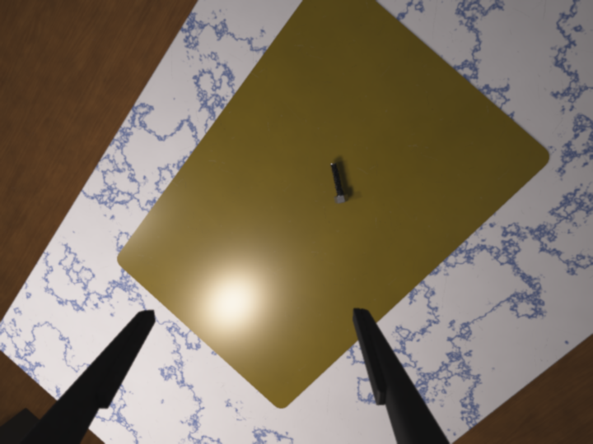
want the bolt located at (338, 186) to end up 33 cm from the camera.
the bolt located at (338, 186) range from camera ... 40.5 cm
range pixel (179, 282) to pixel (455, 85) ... 36.7 cm
